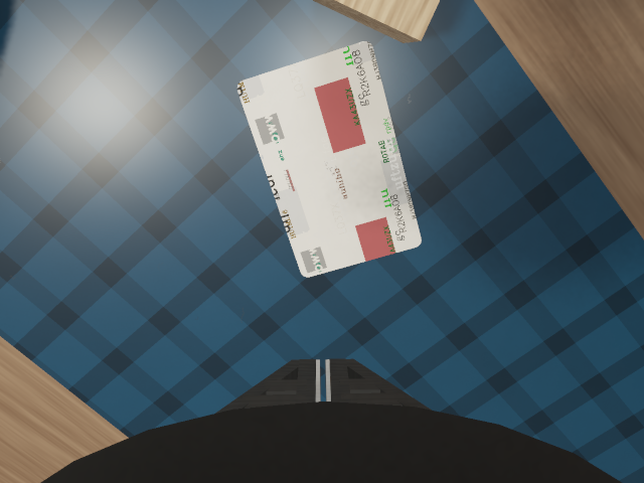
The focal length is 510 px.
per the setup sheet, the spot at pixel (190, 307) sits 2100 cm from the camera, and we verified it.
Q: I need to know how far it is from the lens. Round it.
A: 2100 cm can't be right. It looks like about 23 cm.
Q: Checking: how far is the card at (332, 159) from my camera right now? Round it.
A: Roughly 21 cm
